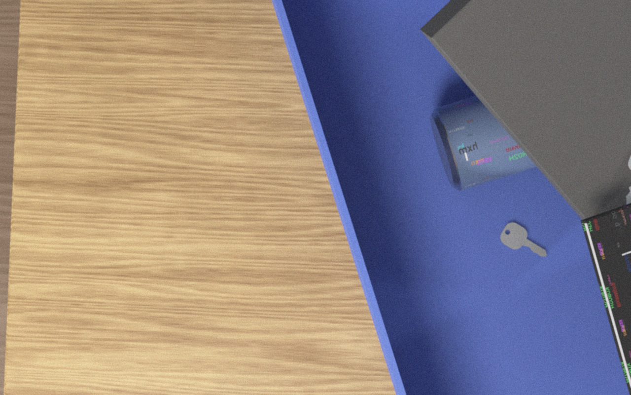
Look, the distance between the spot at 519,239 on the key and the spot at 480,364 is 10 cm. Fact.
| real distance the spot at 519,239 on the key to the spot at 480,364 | 10 cm |
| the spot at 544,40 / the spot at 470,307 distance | 23 cm |
